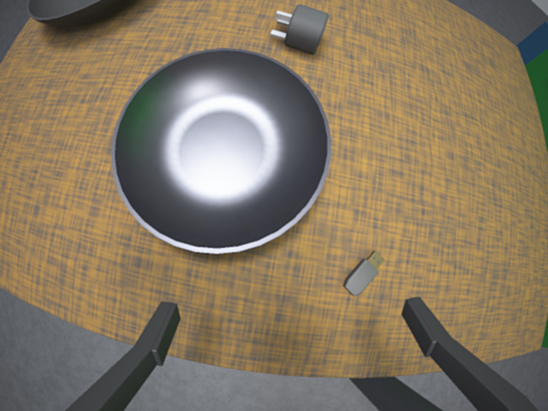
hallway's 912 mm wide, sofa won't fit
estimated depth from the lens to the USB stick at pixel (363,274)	210 mm
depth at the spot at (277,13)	219 mm
